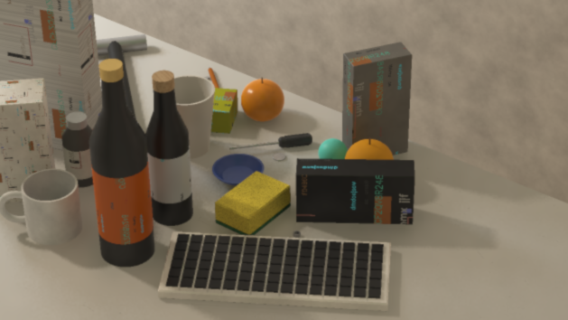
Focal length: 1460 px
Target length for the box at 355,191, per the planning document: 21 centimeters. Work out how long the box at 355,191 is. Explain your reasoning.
Depth ≈ 200.8 cm
Endpoints: (296, 190), (413, 192)
Apparent size = √((413 − 296)² + (192 − 190)²) = 117 px
Actual size = depth × apparent size / focal length = 200.8 × 117 / 1460 = 16.1 cm
